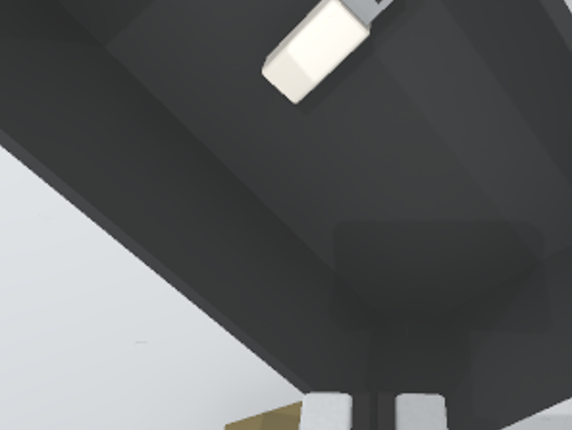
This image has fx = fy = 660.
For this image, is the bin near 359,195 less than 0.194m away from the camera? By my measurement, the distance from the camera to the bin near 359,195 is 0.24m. No
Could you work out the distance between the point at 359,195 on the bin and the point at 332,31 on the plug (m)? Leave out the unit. 0.068
